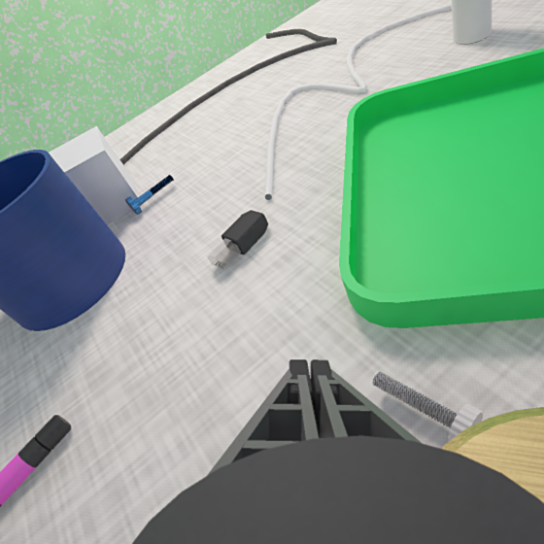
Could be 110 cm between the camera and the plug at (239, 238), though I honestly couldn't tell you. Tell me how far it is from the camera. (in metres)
Somewhere near 0.244 m.

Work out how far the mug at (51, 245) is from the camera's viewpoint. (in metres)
Roughly 0.239 m.

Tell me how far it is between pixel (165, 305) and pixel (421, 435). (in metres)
It comes to 0.152 m.

